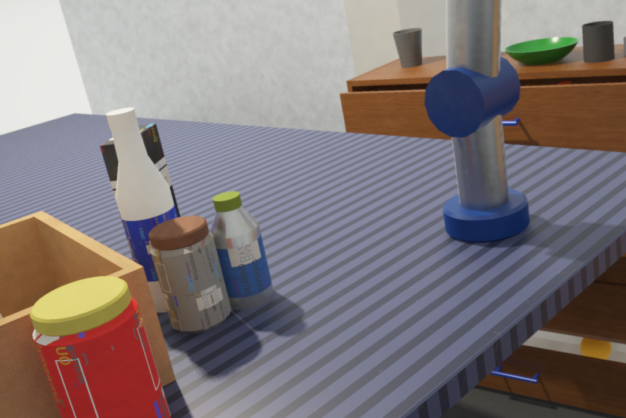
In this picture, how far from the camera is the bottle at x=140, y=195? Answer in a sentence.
Relative to the camera, the bottle at x=140, y=195 sits at a depth of 80 cm.
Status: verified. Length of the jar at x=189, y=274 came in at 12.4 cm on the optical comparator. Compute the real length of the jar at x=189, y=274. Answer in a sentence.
Along its longest axis, the jar at x=189, y=274 measures 12.4 cm.
